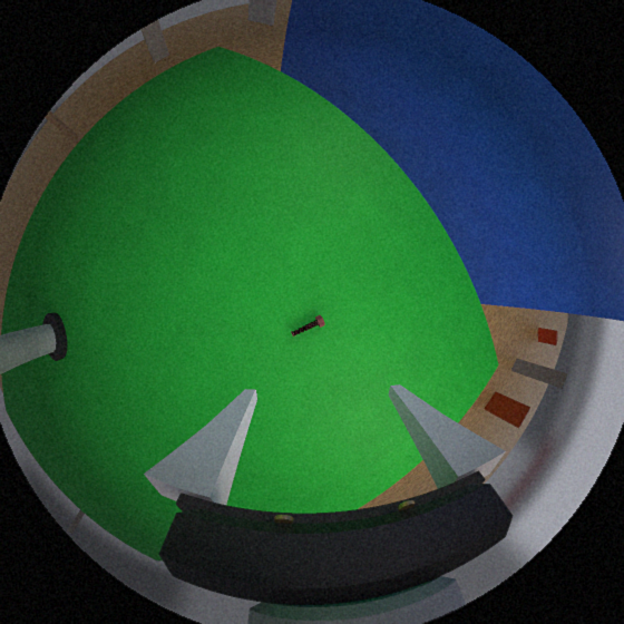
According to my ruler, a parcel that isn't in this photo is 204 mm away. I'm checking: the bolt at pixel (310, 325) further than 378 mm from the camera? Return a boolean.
false
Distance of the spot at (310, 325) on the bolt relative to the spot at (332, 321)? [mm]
about 31 mm
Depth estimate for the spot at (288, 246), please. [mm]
about 239 mm
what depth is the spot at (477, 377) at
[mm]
about 335 mm
